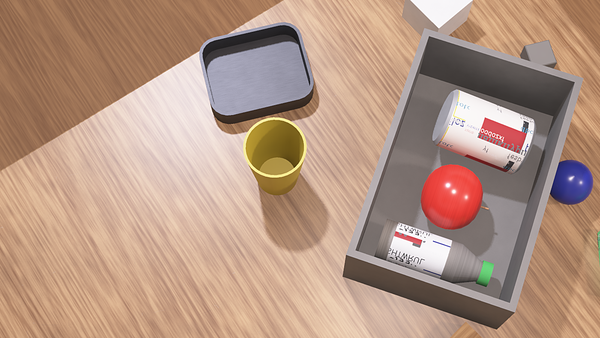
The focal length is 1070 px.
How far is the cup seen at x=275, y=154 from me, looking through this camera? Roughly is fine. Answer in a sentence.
It's 1.4 metres away.
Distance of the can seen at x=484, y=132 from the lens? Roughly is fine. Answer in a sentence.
I'd say 1.3 metres.
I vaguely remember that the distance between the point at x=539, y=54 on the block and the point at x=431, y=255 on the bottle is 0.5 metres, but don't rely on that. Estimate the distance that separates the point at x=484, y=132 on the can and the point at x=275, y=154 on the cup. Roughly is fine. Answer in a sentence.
It's about 0.3 metres.
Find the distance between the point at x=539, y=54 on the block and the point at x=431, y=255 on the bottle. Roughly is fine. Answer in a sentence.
It comes to 0.3 metres.
